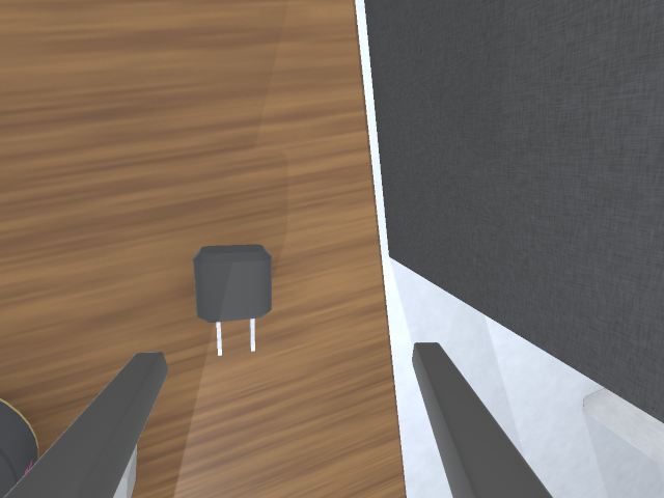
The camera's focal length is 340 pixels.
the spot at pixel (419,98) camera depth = 65.5 centimeters.
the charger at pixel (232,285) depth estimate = 12.1 centimeters.
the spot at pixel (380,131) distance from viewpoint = 84.2 centimeters.
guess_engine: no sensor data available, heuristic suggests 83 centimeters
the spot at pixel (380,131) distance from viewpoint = 84.2 centimeters.
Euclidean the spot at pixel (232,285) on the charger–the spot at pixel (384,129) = 77.8 centimeters.
